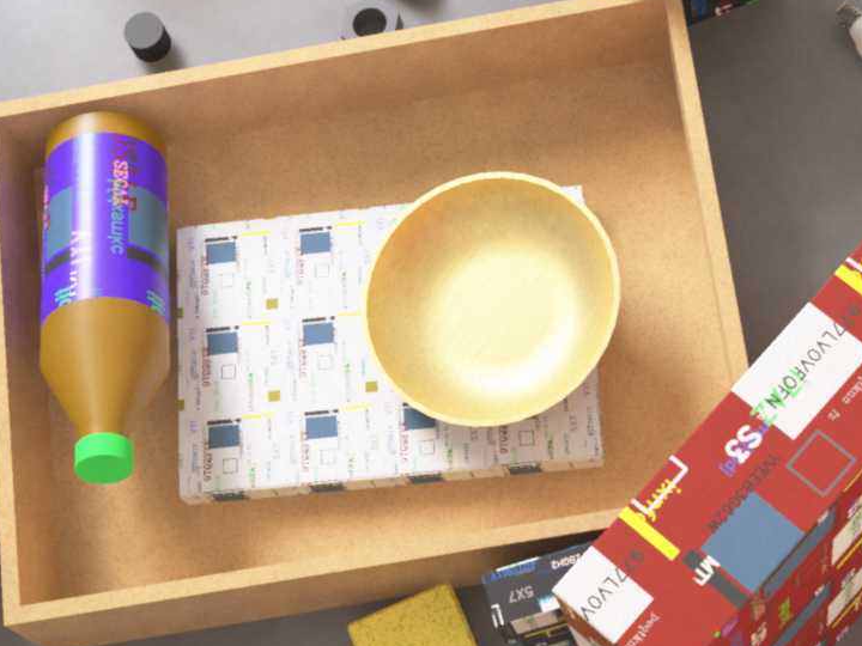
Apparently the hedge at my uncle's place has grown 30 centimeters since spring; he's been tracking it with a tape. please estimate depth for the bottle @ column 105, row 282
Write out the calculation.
True size ≈ 6.6 cm
Edge pixels: (42, 297), (168, 297)
Apparent size = 168 - 42 = 126 px
Focal length ≈ 2170 px
Distance from the camera = focal length · true size / apparent size = 2170 · 6.6 / 126 = 113.7 cm
